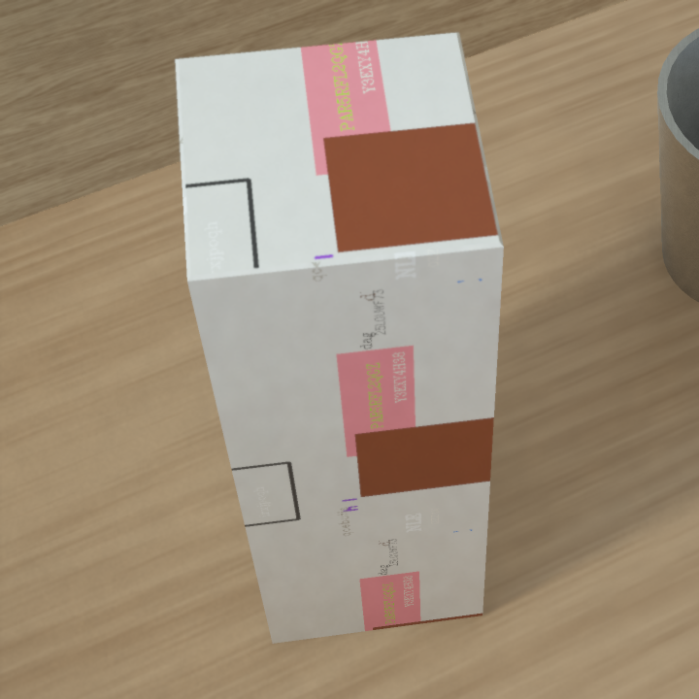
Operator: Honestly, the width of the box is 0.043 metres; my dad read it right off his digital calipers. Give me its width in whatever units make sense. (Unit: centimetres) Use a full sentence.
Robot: The width of the box is 4.3 cm.
